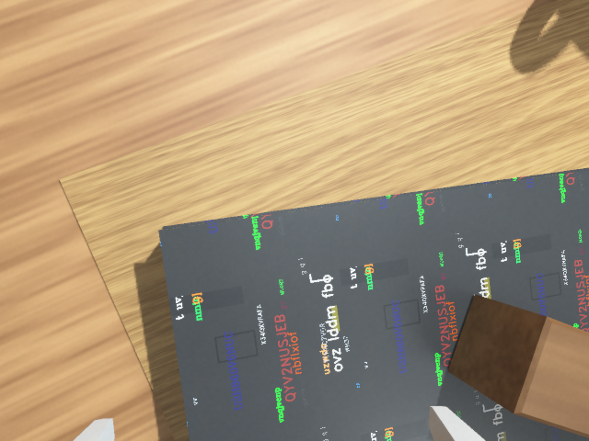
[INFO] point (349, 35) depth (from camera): 19 cm.
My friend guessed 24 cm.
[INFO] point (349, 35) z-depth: 19 cm.
